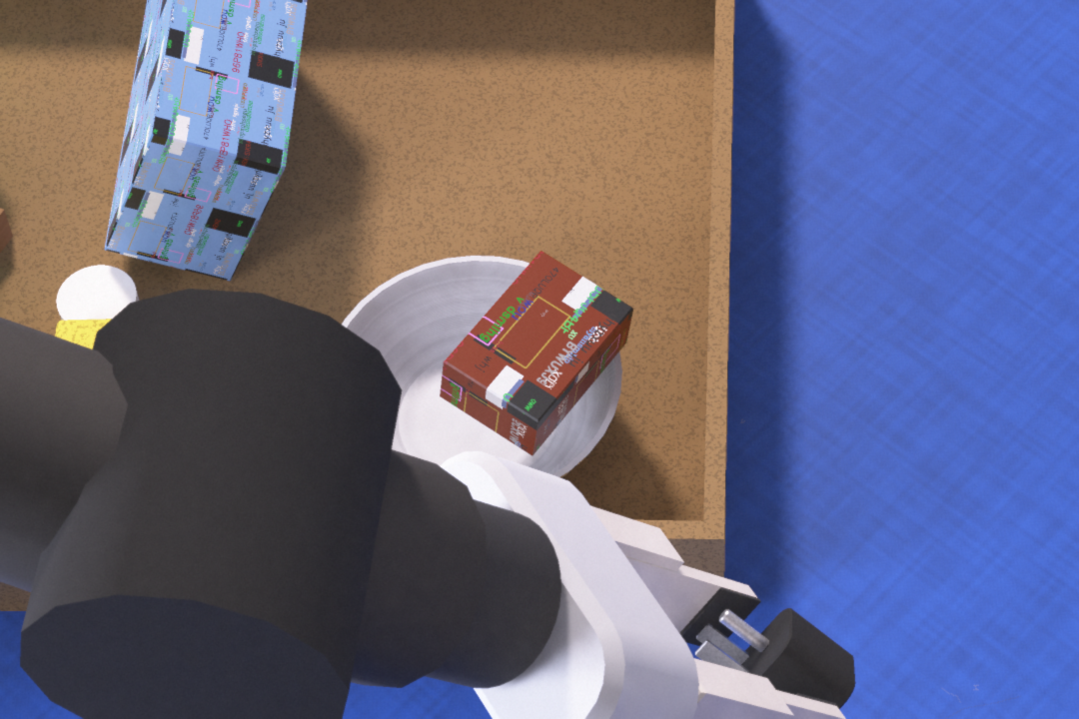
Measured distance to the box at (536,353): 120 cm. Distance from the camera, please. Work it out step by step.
Distance = 120.0 cm (from the question)
So the depth is 120.0 cm.
